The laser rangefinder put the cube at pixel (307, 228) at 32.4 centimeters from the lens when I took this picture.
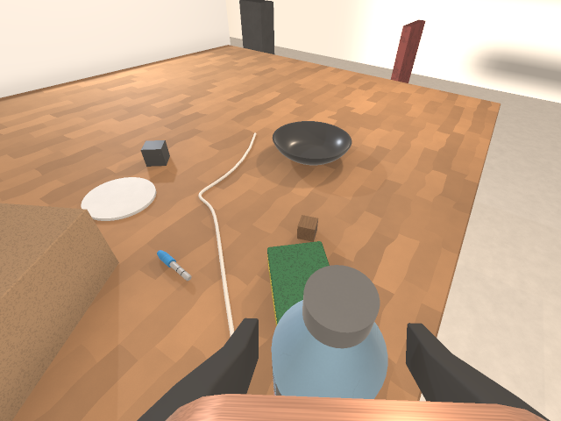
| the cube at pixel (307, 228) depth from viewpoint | 32.4 centimeters |
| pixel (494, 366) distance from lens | 107.3 centimeters |
